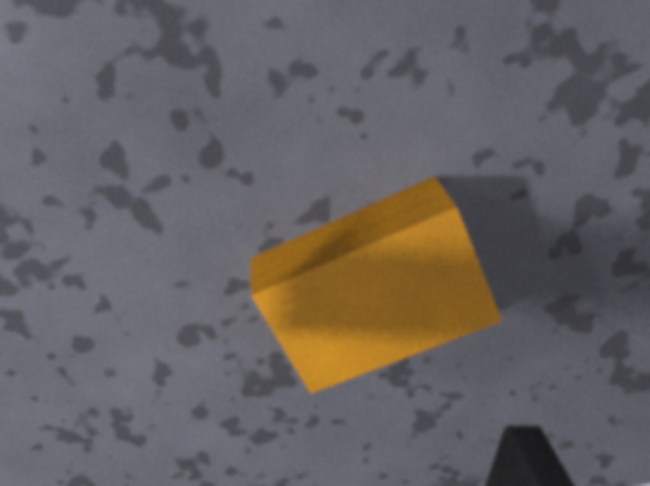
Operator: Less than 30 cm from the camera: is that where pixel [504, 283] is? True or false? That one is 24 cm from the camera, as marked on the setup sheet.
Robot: True.
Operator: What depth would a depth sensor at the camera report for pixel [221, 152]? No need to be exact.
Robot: ~20 cm.
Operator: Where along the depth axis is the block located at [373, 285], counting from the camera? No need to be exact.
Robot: ~20 cm.
